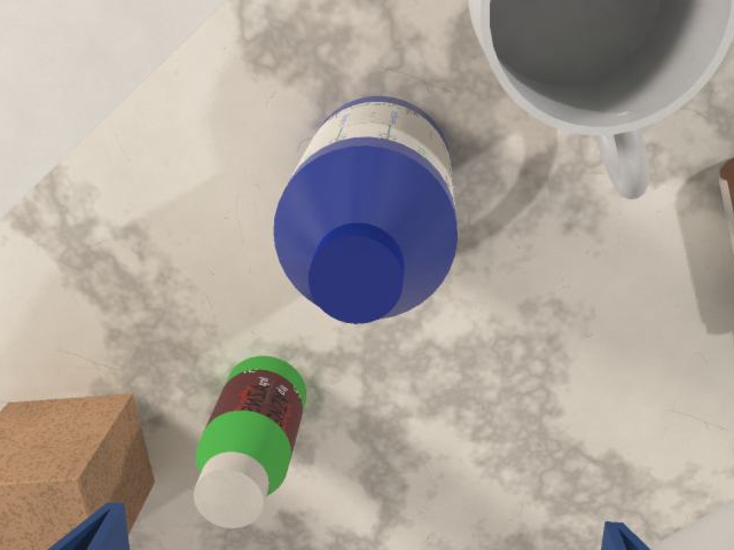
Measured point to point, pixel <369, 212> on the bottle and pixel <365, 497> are 235 mm apart.
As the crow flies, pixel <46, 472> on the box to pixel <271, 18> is 229 mm.
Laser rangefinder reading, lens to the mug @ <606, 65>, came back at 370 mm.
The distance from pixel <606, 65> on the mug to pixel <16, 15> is 263 mm.
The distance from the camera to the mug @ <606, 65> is 370 mm.
